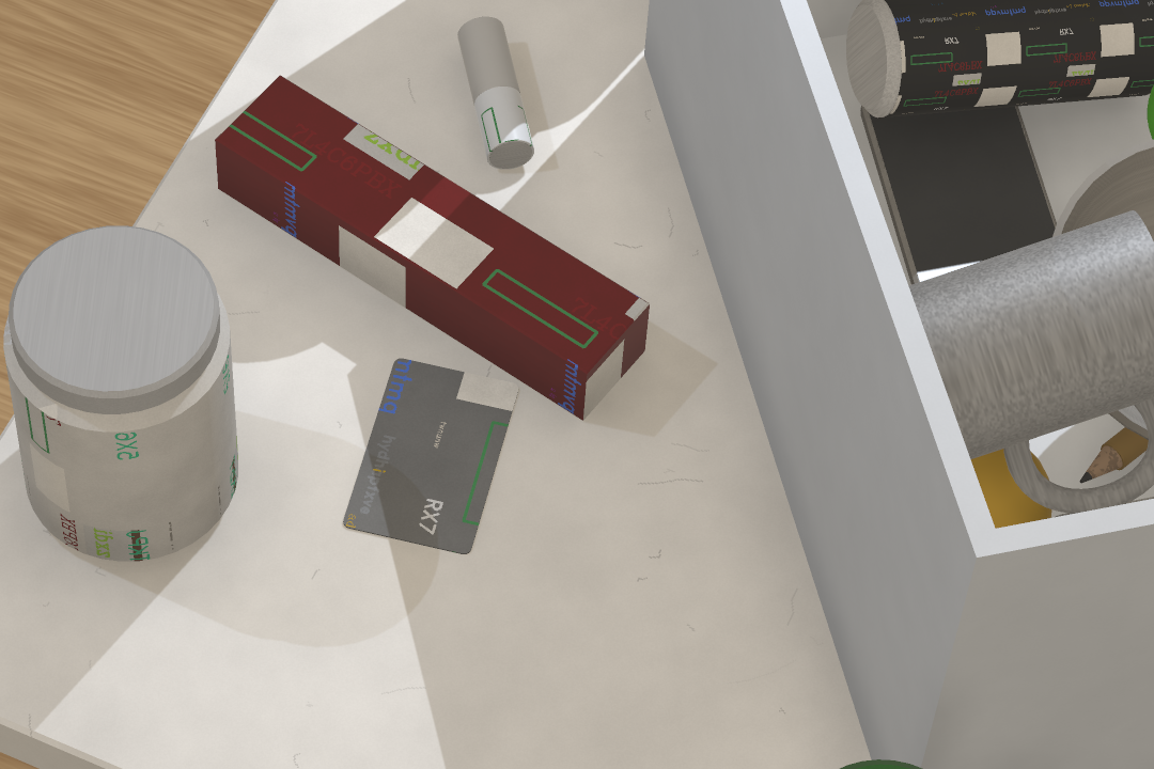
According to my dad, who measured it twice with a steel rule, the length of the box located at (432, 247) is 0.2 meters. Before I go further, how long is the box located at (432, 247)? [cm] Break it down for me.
Real span = 20.0 cm (from the question)
So the length is 20.0 cm.
